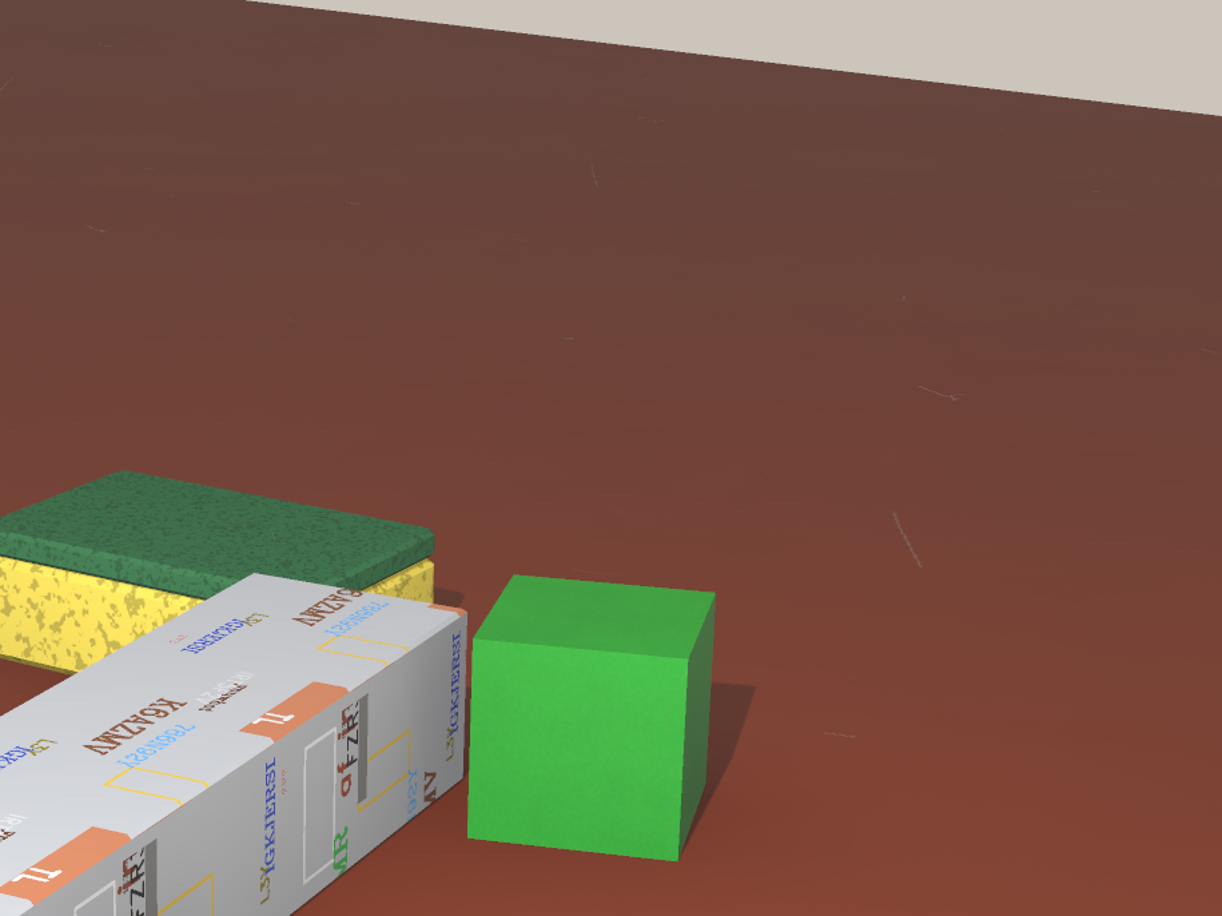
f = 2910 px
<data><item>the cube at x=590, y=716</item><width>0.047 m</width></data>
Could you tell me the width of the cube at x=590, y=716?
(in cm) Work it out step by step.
Physical size = 4.7 cm (from the question)
Answer: 4.7 cm
